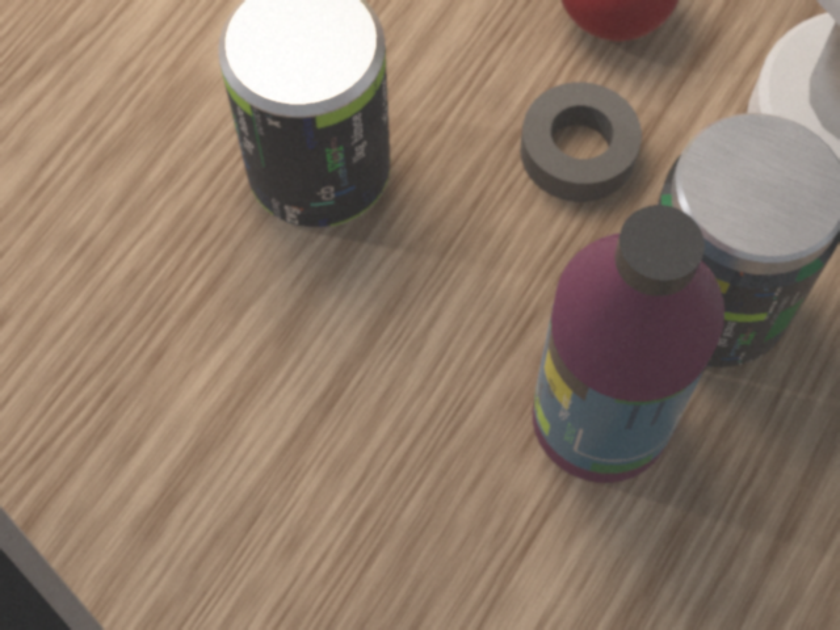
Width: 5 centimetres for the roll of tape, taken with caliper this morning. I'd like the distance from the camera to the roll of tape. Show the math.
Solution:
True size ≈ 5.0 cm (your figure)
Edges: (523, 127), (637, 156)
Apparent size = √((637 − 523)² + (156 − 127)²) = 118 px
Focal length ≈ 1330 px
Distance = focal length × true size / apparent size = 1330 × 5.0 / 118 = 56.4 cm
